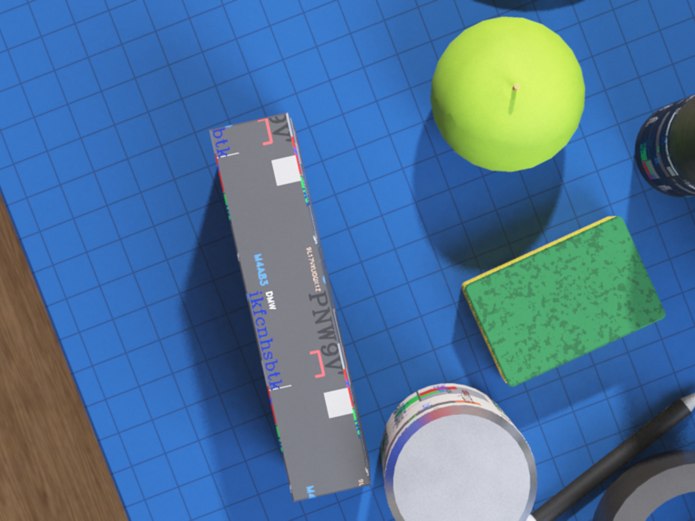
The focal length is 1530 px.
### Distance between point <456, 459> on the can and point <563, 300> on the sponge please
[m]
0.125 m

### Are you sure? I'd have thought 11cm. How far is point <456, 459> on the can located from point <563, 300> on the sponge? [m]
0.125 m

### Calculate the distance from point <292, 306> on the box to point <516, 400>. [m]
0.161 m

